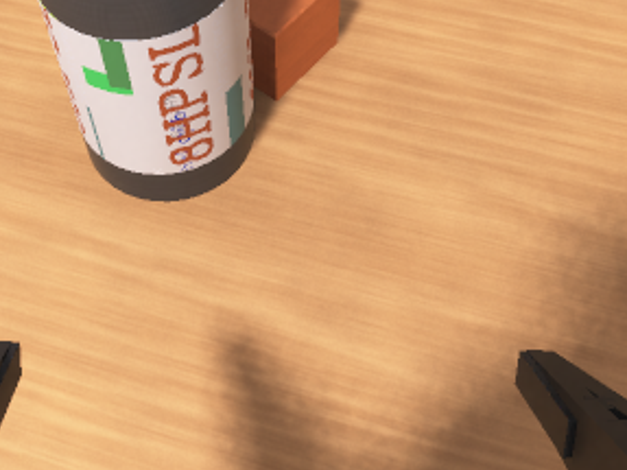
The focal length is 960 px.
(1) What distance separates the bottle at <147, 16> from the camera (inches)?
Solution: ~8.6 inches
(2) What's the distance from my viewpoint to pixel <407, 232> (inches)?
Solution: ~11.2 inches
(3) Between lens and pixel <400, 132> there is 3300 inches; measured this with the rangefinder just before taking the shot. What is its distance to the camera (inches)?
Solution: It looks closer to 11.9 inches, so I'd double-check that 3300 inches.
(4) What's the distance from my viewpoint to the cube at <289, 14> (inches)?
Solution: ~11.2 inches
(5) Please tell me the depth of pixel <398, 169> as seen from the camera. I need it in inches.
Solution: ~11.6 inches
